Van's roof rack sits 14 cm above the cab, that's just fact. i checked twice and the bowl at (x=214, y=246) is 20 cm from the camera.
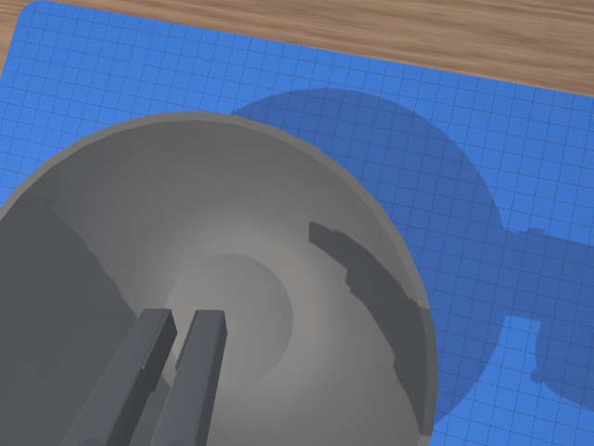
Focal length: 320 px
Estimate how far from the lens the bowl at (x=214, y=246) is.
20 cm
